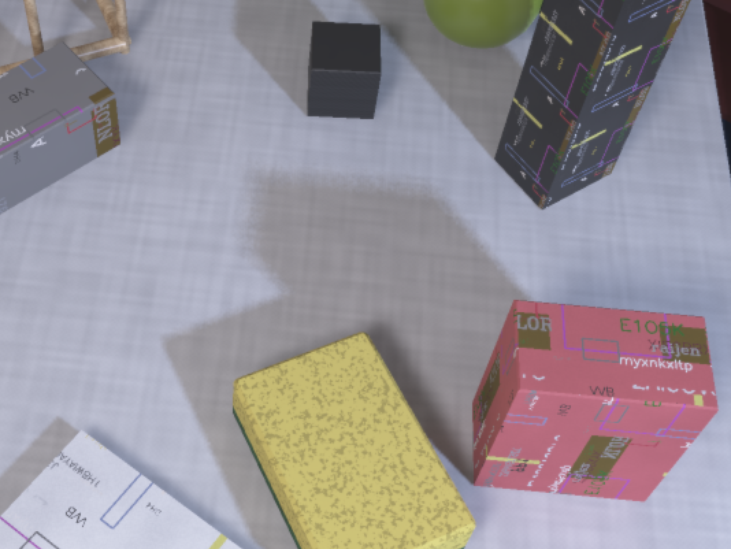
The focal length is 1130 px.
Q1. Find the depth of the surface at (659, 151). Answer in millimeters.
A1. Depth: 602 mm.

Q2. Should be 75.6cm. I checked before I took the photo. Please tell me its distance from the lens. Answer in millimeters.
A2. The depth is 756 mm.

